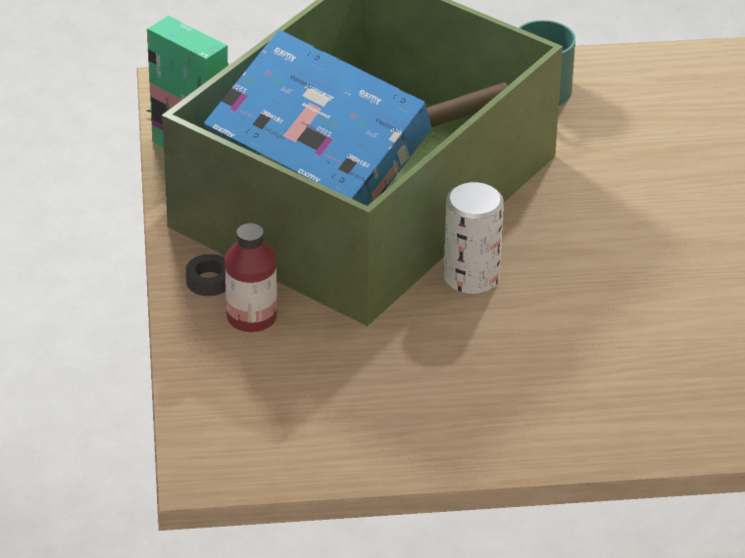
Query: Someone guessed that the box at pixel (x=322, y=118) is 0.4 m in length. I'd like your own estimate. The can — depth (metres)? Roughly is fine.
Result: 3 m
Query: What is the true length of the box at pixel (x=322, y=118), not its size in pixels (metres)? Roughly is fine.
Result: 0.2 m
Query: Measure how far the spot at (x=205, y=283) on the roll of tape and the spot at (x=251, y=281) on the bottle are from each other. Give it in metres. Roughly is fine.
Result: 0.1 m
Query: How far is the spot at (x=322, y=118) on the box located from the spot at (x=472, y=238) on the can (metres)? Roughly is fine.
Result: 0.2 m
